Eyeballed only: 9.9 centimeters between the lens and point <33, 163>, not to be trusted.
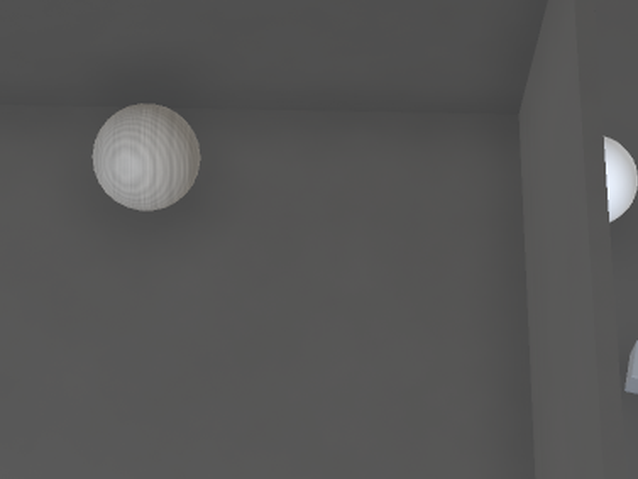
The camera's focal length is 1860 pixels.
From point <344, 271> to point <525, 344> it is 12 centimeters.
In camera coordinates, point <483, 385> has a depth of 113 centimeters.
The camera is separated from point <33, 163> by 118.6 centimeters.
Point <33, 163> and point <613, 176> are 36.6 centimeters apart.
